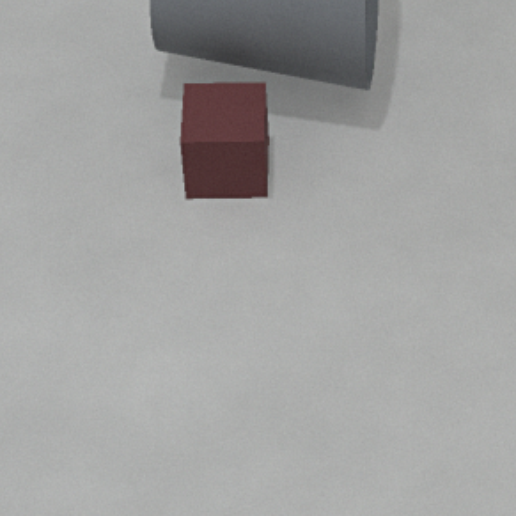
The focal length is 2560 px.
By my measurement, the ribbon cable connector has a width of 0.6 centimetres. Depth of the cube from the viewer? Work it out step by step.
Actual span ≈ 3.5 cm
Edges: (181, 140), (268, 140)
Apparent span = 268 − 181 = 87 px
Depth = focal length × actual span ÷ apparent span = 2560 × 3.5 ÷ 87 = 103.0 cm
